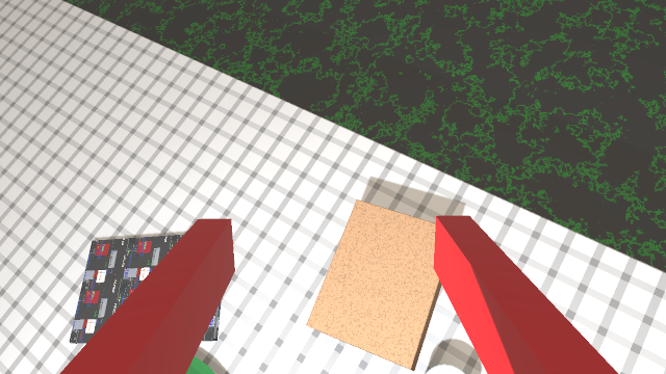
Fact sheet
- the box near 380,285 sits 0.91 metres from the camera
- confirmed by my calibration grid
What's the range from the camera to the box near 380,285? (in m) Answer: 0.91 metres.
